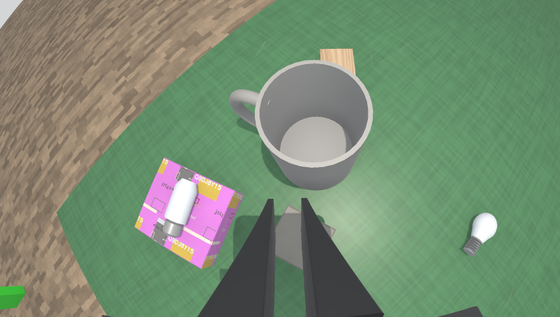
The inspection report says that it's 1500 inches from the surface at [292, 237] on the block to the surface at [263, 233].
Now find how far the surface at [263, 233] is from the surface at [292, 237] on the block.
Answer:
I think there's been a mix-up: it looks like 5.7 inches, not 1500 inches.
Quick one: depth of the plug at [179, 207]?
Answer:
8.3 inches.
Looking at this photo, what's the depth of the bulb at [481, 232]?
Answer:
7.6 inches.
